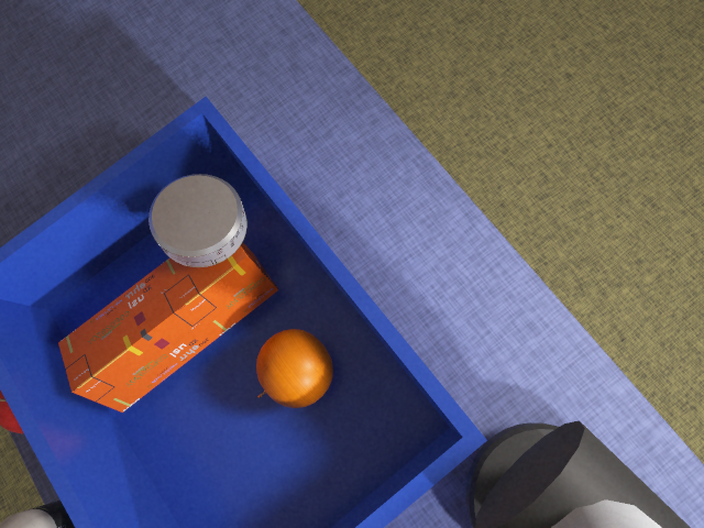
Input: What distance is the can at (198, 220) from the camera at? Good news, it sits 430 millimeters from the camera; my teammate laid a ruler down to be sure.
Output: You said it's 430 millimeters.
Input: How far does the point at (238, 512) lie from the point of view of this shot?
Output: That's 473 millimeters.
